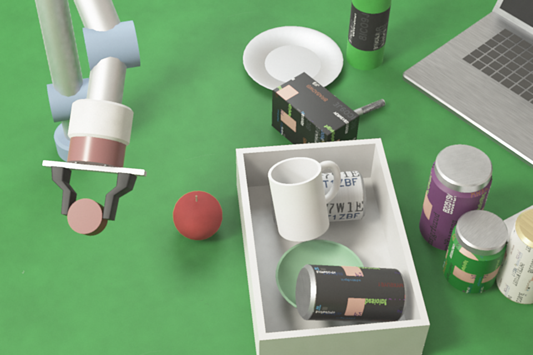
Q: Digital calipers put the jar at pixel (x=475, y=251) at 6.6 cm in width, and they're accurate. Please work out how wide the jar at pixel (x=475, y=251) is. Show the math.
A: Real size = 6.6 cm (as stated)
There's nothing to calculate: the width is 6.6 cm.
